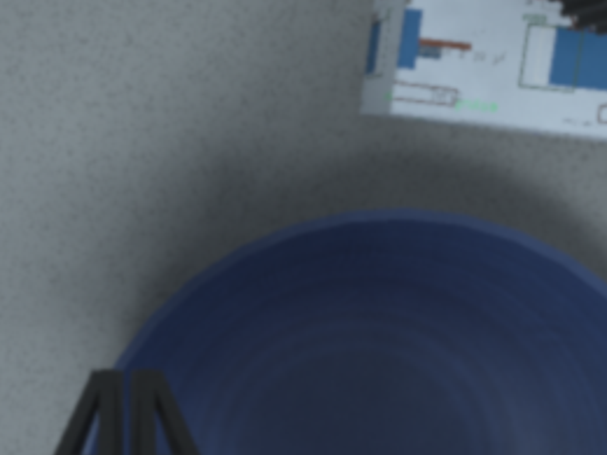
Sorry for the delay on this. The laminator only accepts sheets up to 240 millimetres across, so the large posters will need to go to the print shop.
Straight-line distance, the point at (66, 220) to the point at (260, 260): 66 millimetres.
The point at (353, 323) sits 243 millimetres from the camera.
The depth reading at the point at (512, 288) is 232 millimetres.
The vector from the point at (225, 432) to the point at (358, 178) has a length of 93 millimetres.
